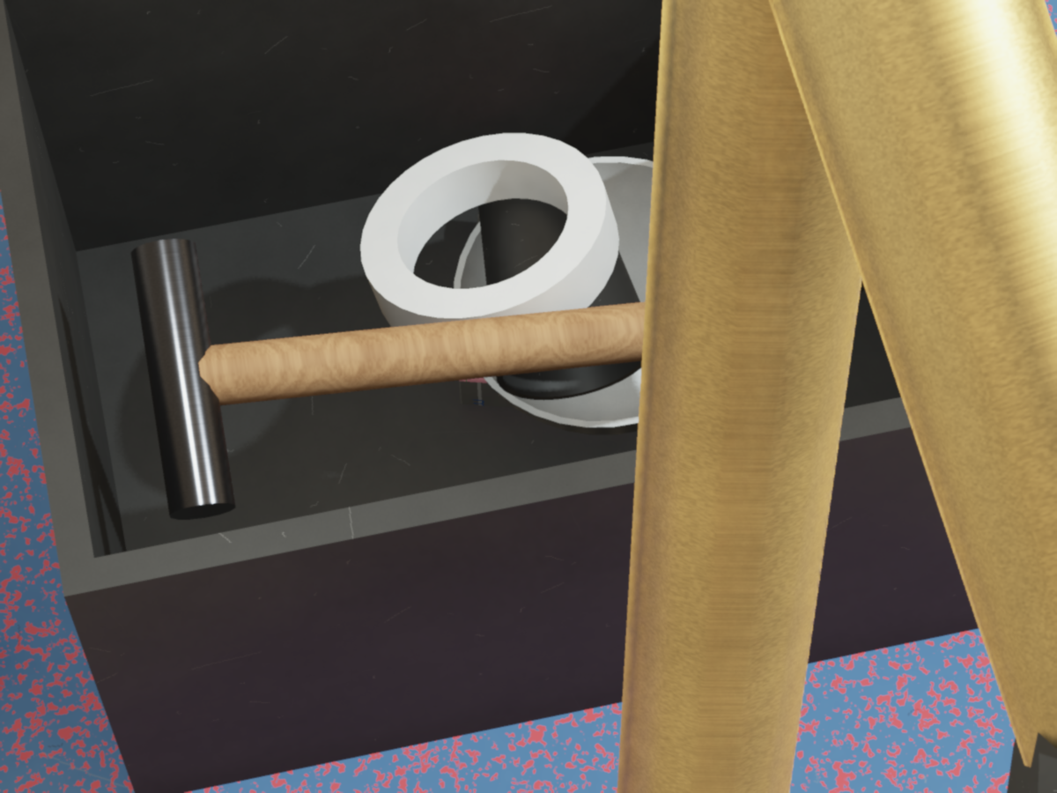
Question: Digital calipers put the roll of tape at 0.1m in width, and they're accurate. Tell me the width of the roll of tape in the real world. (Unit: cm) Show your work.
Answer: Physical span = 10.0 cm, as given
Answer: 10.0 cm
